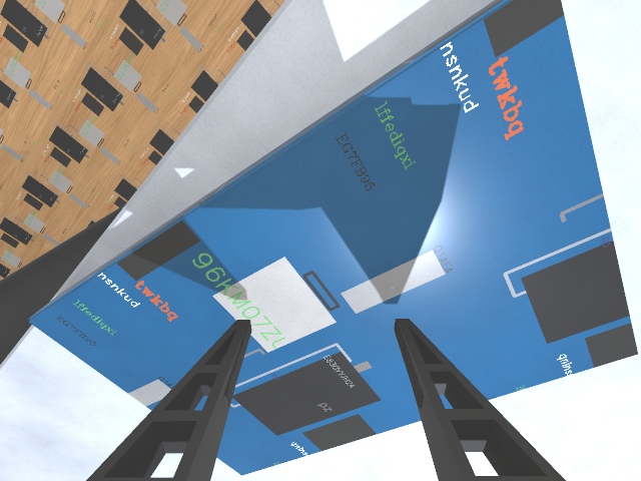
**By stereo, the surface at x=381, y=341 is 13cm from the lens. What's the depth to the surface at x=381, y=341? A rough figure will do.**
That's 13cm.

